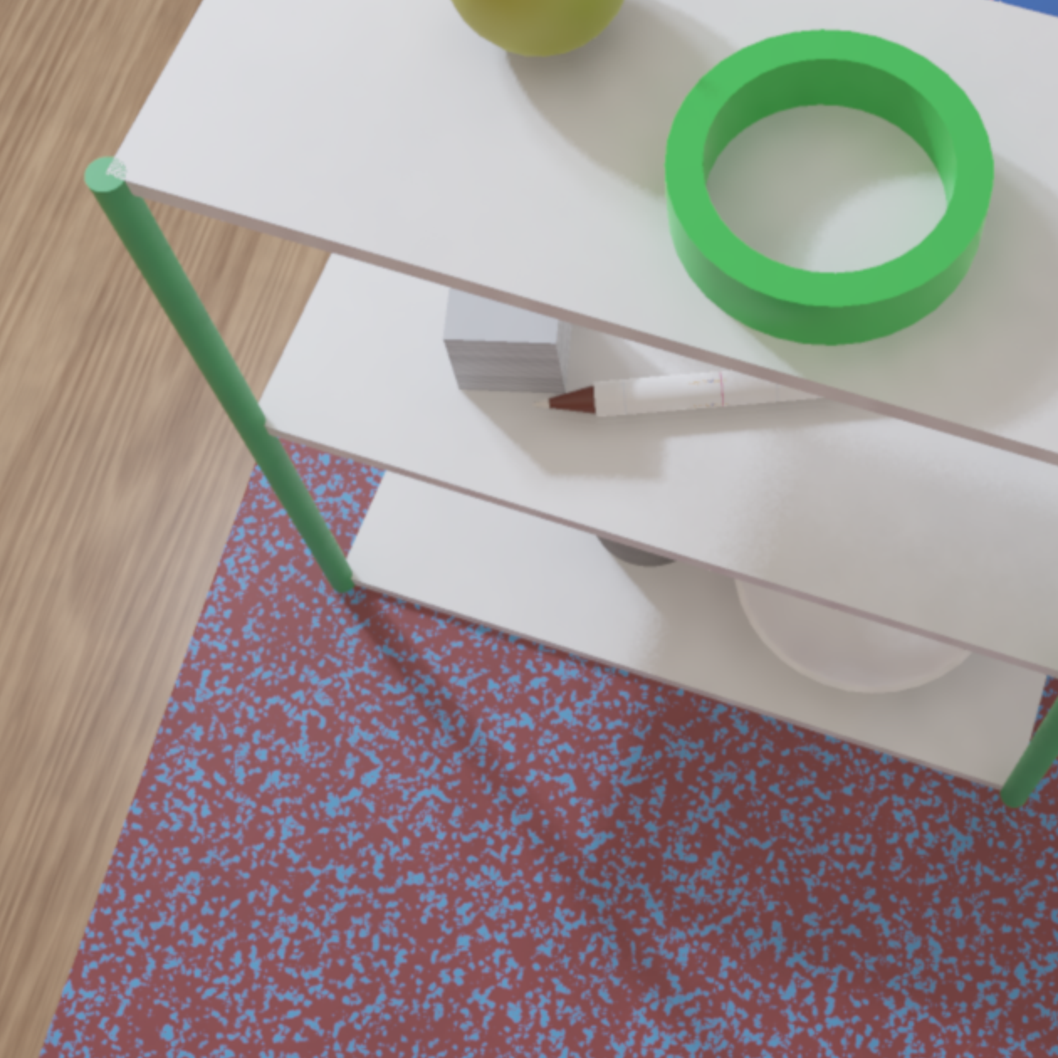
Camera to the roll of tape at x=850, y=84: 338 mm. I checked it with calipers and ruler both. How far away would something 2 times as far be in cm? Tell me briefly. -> That would be 67.6 cm.
